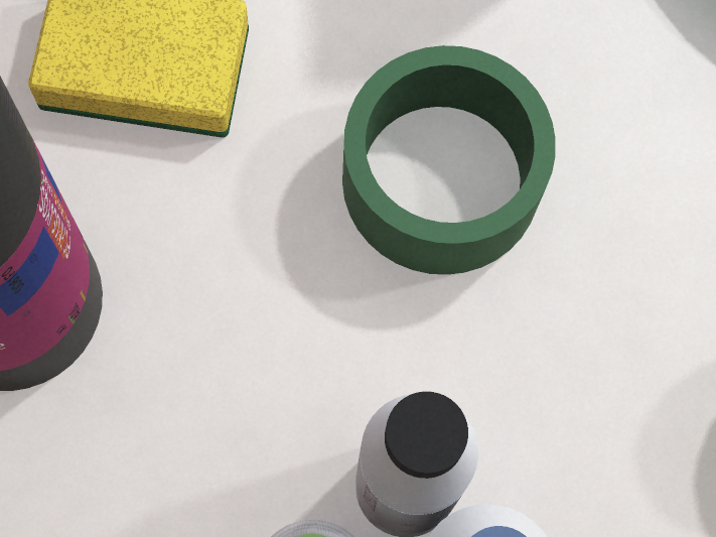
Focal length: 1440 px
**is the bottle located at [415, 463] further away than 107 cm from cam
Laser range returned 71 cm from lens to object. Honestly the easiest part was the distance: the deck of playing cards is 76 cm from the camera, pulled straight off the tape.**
Nope.

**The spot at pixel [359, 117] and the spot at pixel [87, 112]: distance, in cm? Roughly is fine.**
19 cm.

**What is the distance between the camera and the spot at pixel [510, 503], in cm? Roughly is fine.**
89 cm.

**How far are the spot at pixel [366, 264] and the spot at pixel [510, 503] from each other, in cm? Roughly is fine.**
18 cm.

